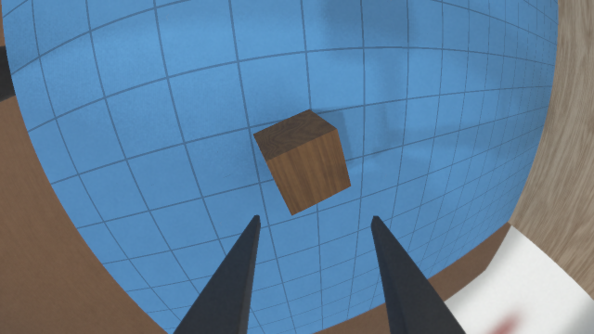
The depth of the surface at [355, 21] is 191 millimeters.
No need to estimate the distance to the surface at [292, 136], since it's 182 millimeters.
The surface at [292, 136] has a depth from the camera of 182 millimeters.
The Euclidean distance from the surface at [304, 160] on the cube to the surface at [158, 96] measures 124 millimeters.
